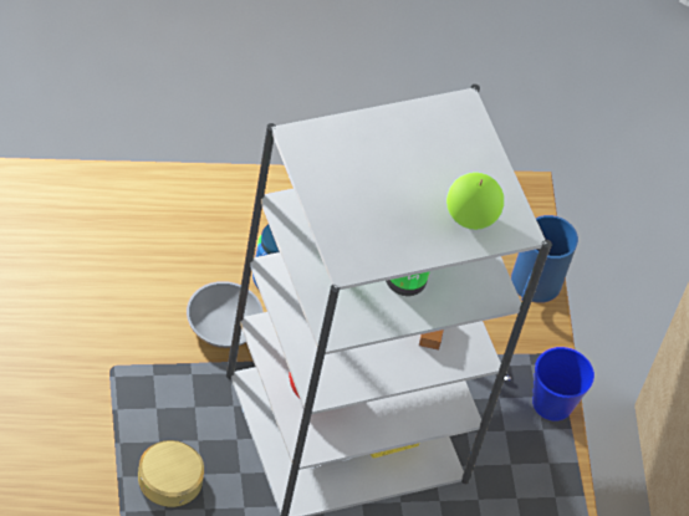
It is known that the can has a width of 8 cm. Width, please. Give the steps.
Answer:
Physical size = 8.0 cm (as stated)
There's nothing to calculate: the width is 8.0 cm.
